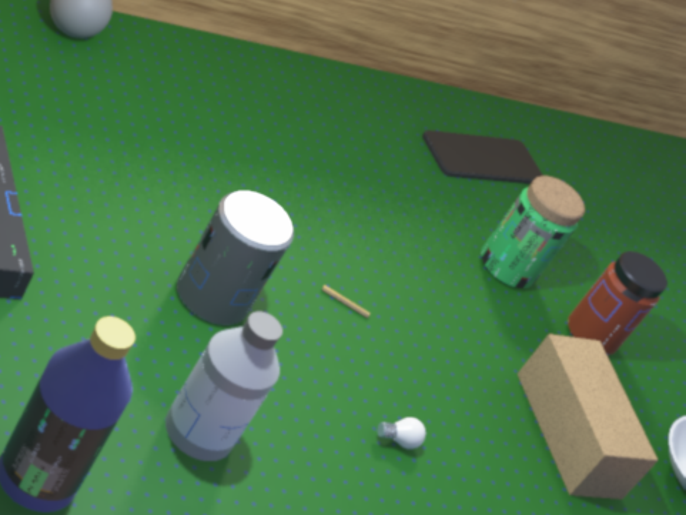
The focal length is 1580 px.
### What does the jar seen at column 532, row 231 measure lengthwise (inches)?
4.9

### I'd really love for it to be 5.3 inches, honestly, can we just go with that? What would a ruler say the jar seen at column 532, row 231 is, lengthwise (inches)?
4.9

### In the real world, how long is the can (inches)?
4.9

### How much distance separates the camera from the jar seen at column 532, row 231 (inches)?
65.3

